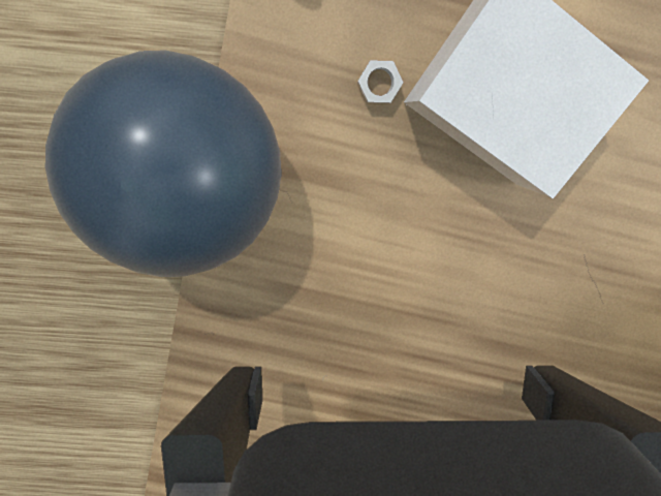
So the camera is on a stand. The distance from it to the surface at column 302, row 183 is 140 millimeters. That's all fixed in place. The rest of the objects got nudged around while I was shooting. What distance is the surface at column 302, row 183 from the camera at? 140 millimeters from the camera.
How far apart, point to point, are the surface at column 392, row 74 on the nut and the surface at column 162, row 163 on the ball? Straight line: 69 millimeters.
